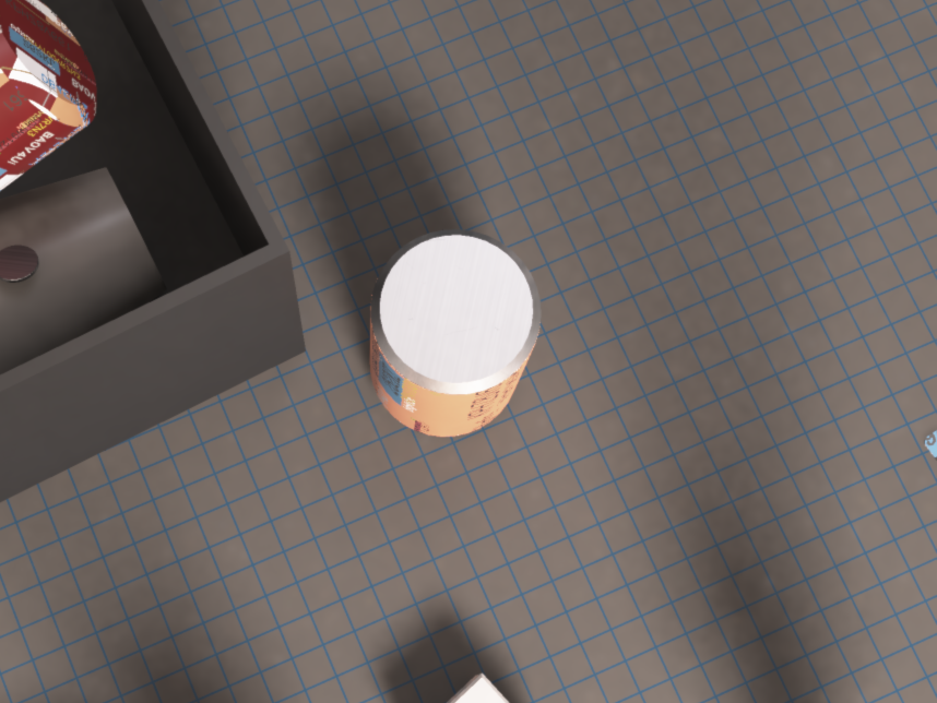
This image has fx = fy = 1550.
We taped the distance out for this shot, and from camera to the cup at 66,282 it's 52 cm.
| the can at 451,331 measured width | 5 cm |
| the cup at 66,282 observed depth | 52 cm |
